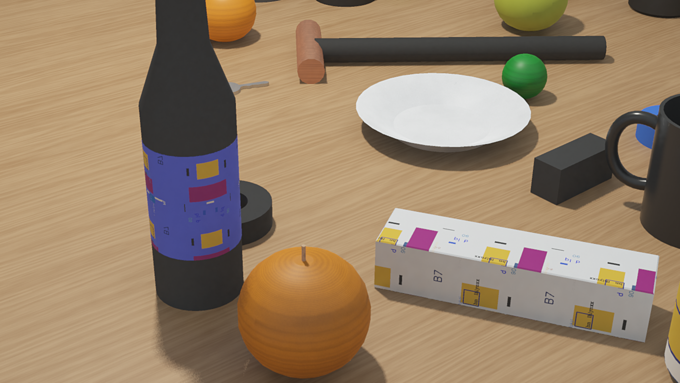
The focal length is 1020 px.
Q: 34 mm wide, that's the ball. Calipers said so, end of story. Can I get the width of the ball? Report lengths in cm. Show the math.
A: True size = 3.4 cm (from the question)
No estimate is needed, so the answer is 3.4 cm.
